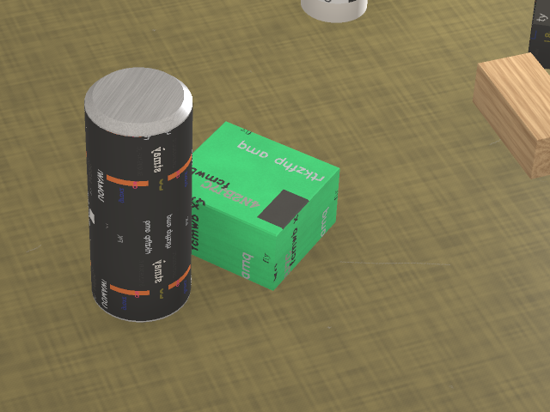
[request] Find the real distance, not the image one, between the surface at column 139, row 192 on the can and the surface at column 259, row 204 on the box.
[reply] around 10 cm
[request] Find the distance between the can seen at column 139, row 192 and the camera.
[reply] around 89 cm
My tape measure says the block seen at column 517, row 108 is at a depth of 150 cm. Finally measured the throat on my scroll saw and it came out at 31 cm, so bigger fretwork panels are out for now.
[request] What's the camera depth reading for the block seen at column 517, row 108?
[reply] 150 cm
